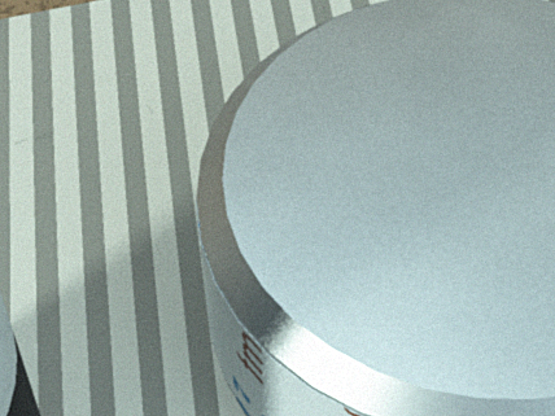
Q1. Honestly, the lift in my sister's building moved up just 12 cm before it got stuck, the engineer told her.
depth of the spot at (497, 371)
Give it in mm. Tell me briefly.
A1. The depth is 162 mm.

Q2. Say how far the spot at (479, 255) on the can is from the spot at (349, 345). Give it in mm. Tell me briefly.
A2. Roughly 23 mm.

